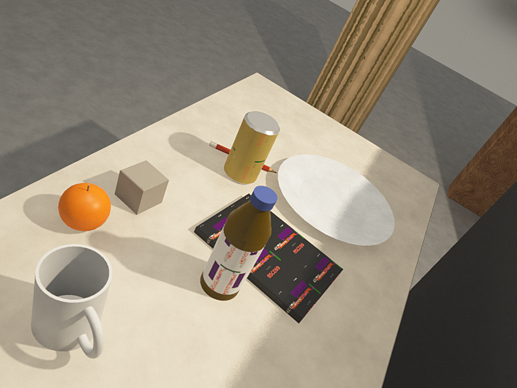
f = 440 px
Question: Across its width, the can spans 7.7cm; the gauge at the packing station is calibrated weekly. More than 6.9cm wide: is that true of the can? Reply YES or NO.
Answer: YES

